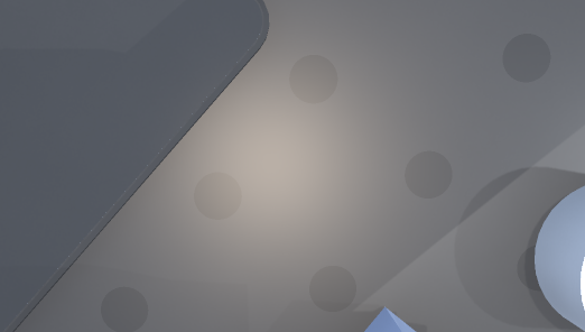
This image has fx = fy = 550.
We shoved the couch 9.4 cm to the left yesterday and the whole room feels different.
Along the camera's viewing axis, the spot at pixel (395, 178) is 16.8 cm out.
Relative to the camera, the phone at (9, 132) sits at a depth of 15.1 cm.
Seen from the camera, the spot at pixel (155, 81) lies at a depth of 15.2 cm.
